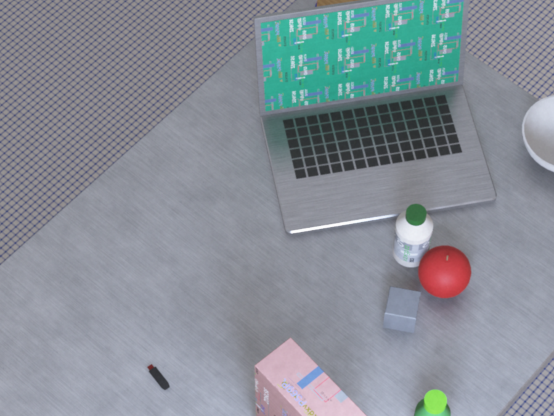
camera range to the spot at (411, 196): 2.37 metres
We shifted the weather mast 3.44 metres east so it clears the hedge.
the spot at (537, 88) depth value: 3.64 metres
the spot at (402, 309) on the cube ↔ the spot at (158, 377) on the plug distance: 0.36 metres
